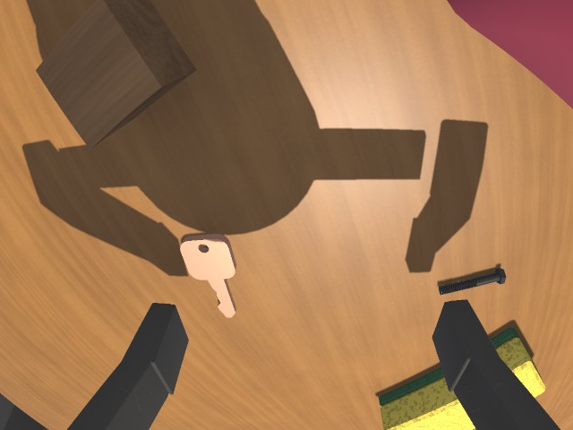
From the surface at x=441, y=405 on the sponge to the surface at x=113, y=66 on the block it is 7.7 inches.
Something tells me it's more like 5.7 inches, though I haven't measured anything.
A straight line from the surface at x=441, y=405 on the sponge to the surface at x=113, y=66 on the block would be 7.7 inches long.
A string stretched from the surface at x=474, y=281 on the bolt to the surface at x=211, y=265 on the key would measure 4.2 inches.
